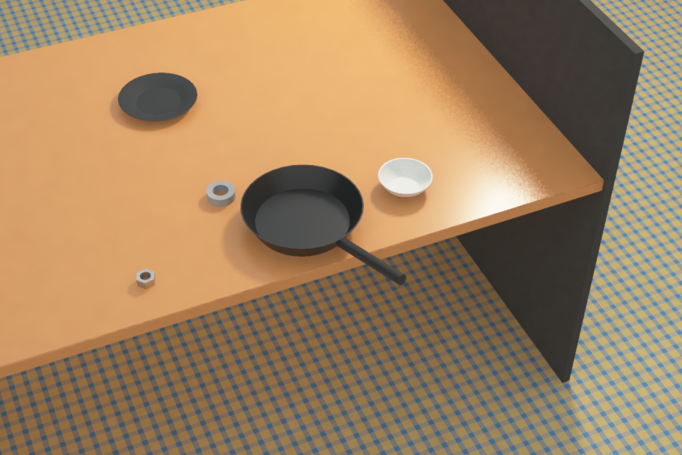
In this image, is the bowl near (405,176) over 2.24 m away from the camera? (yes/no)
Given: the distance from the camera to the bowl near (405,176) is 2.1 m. No
